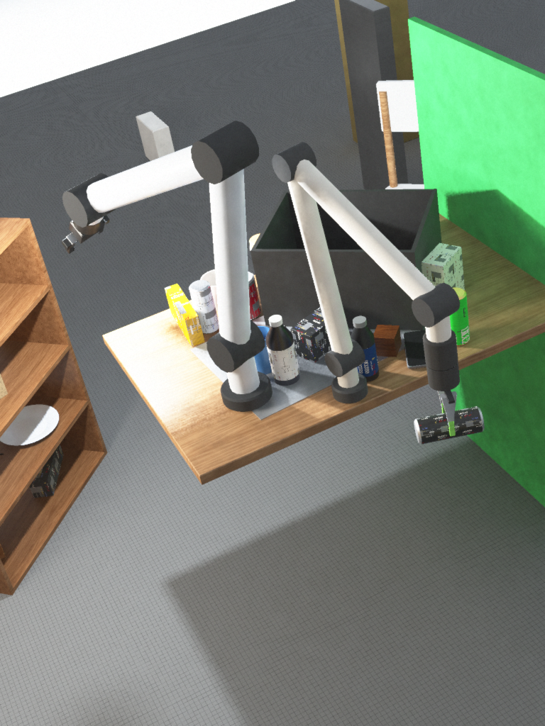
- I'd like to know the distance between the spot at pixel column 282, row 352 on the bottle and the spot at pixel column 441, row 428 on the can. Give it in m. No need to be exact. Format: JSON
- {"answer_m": 0.5}
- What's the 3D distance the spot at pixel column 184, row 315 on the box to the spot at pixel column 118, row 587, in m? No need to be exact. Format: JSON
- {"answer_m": 0.9}
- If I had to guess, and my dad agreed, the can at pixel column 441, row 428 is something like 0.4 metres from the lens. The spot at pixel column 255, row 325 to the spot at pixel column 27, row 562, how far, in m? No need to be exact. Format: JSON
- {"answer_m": 1.3}
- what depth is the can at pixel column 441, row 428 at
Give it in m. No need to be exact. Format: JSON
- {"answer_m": 2.2}
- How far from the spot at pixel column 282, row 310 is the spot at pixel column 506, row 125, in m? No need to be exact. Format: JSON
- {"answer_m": 0.7}
